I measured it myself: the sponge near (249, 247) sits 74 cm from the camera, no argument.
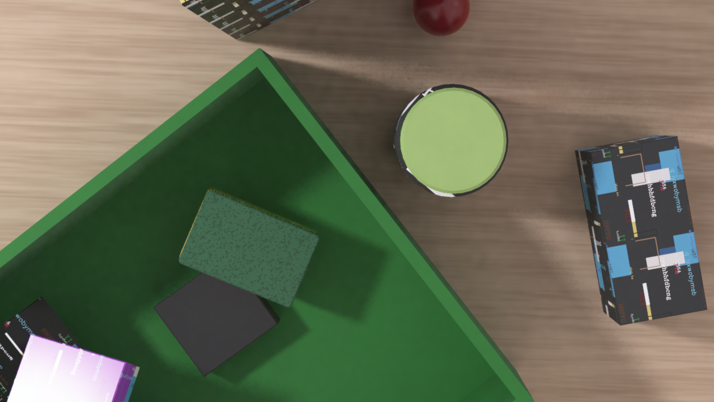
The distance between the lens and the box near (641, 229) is 72.9 cm.
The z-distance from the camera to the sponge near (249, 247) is 74 cm.
